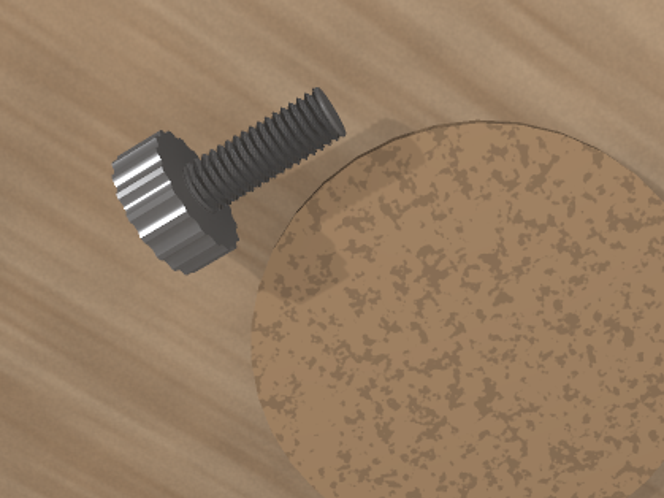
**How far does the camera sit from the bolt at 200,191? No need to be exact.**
Maybe 15cm.

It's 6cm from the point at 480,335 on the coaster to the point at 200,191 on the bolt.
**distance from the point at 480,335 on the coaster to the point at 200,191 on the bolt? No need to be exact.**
Straight line: 6cm.

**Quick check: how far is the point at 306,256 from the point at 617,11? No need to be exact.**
7cm

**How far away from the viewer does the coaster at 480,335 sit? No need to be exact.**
16cm from the camera.

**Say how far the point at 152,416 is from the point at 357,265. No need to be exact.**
Straight line: 5cm.

